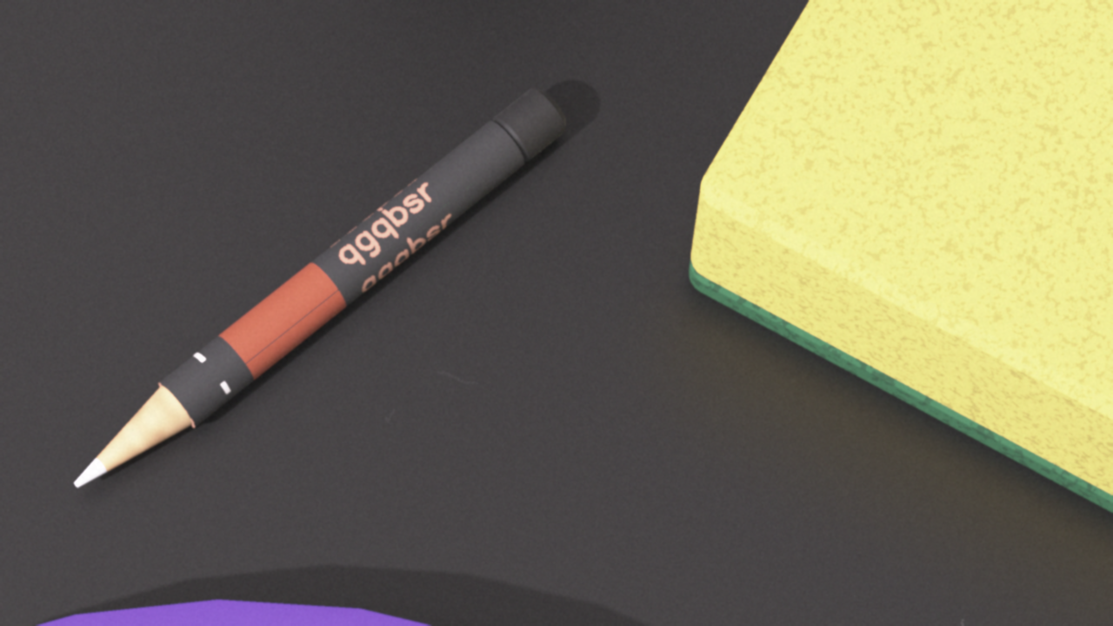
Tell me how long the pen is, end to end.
About 9.5 centimetres
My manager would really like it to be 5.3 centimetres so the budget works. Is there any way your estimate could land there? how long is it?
About 9.5 centimetres
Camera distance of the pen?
About 54.6 centimetres
